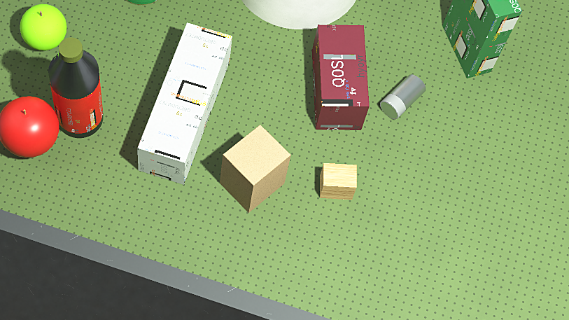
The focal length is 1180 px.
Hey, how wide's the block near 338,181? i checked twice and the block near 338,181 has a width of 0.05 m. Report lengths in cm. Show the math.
True size = 5.0 cm, as given
So the width is 5.0 cm.
